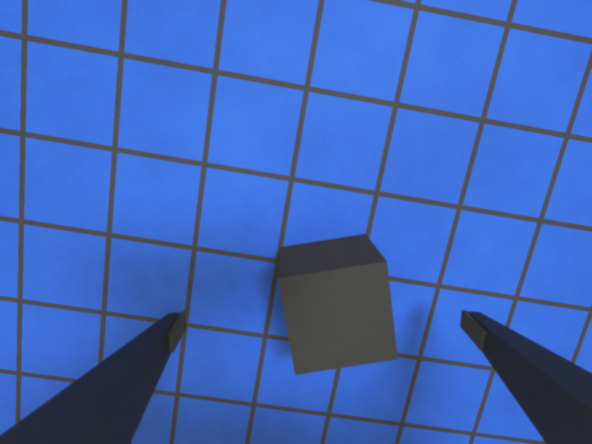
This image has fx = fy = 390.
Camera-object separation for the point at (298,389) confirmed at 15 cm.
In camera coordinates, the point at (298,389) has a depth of 15 cm.
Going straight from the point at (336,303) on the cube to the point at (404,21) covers 8.9 cm.
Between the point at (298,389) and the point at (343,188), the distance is 7.9 cm.
